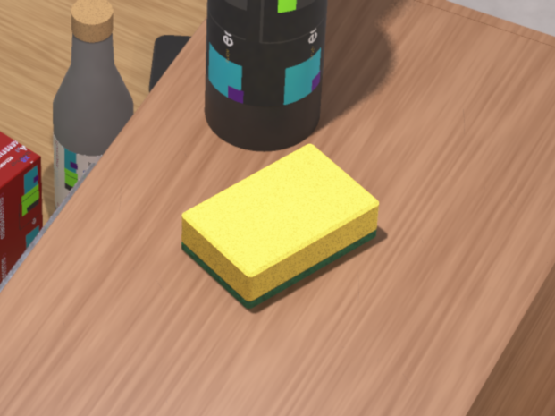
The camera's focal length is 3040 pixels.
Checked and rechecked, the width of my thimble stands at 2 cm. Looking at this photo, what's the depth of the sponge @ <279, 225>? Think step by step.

Real span: about 11.1 cm
Edges: (202, 269), (355, 181)
Span in pixels = sqrt((355 - 202)^2 + (269 - 181)^2) = 177 px
Distance from the camera = focal length * real span / span in pixels = 3040 * 11.1 / 177 = 190.6 cm
